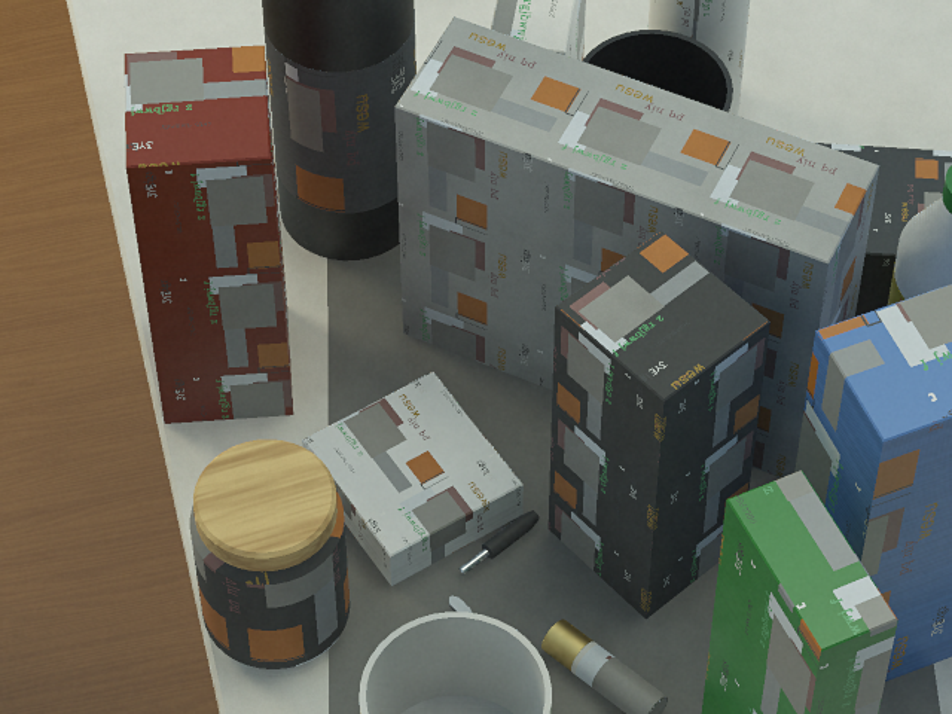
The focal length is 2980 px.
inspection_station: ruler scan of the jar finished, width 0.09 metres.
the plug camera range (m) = 1.9
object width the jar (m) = 0.09
